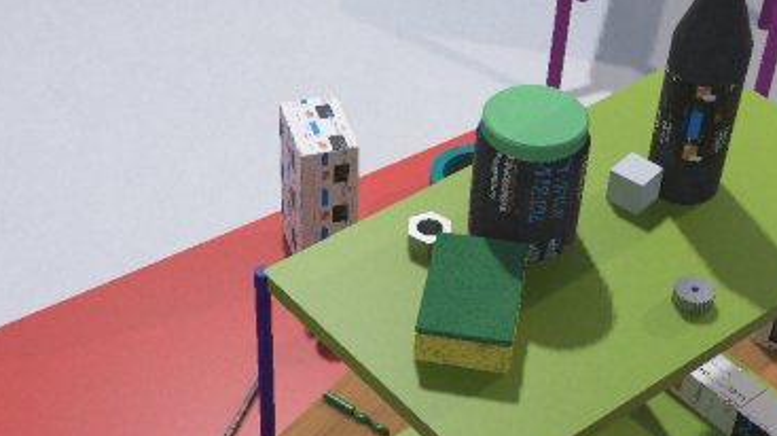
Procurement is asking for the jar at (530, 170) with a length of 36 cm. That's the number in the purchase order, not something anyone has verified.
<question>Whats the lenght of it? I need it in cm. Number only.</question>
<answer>11.6</answer>
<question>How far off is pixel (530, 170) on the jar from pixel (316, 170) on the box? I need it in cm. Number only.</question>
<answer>44</answer>
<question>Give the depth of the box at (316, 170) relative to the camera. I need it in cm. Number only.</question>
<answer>145.3</answer>
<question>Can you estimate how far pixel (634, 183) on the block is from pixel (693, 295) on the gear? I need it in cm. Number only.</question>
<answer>11.5</answer>
